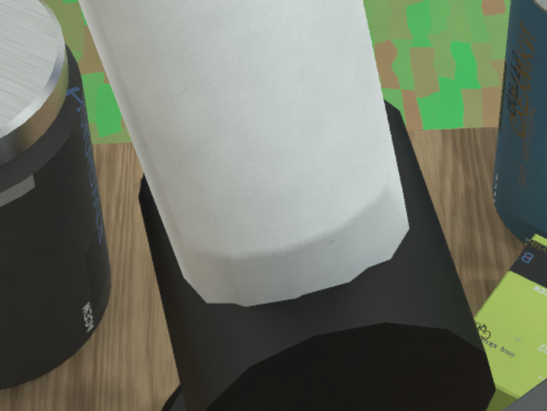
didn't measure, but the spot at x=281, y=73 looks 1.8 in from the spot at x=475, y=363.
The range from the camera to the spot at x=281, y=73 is 15.8 in.
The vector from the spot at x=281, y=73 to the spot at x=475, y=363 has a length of 4.5 in.
